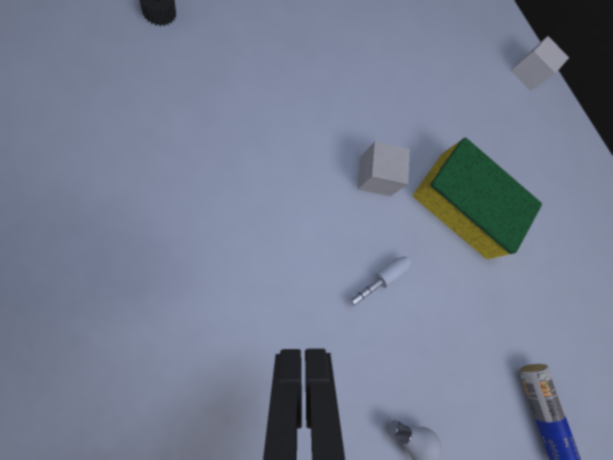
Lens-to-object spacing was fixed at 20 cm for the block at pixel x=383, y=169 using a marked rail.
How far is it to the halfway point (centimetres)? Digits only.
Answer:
10
